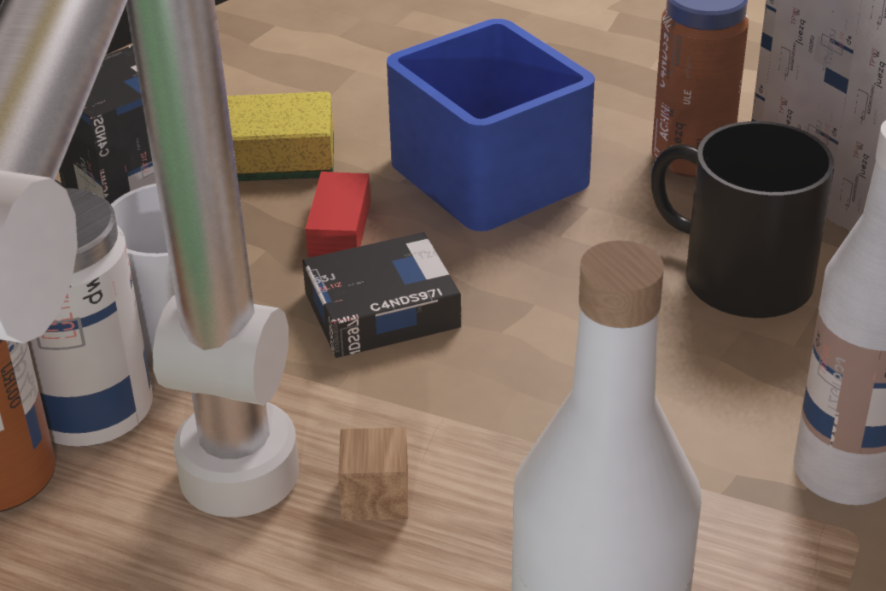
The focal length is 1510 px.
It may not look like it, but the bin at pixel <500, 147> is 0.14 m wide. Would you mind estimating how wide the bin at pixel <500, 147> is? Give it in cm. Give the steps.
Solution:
Physical span: about 14.0 cm (from the question)
There's nothing to calculate: the width is 14.0 cm.
